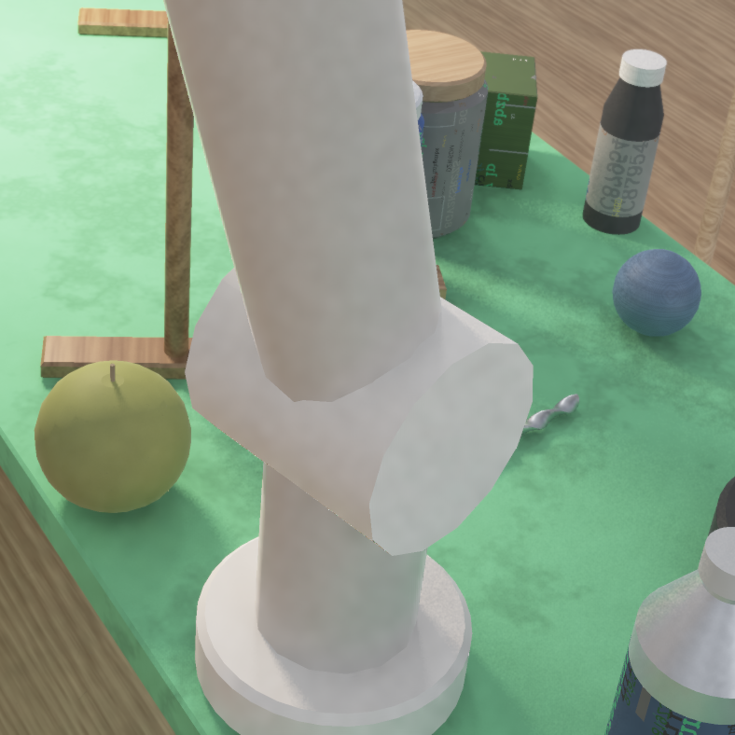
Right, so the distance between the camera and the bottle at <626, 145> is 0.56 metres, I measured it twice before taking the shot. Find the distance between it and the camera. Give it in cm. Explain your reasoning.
Depth ≈ 56.0 cm, as given
So the depth is 56.0 cm.
